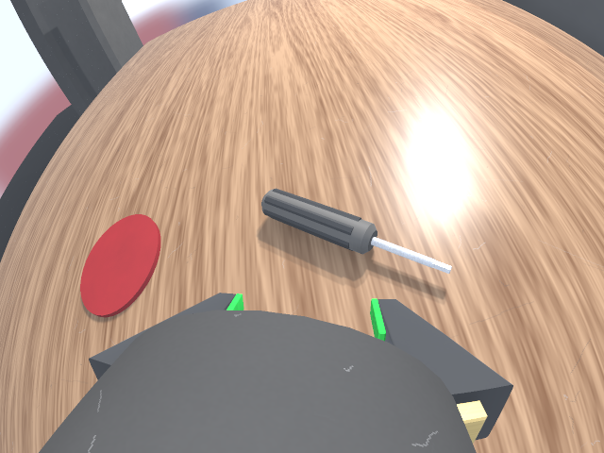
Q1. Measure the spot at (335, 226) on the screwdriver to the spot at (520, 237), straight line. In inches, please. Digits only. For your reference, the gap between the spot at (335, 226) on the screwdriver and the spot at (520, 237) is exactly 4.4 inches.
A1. 4.4

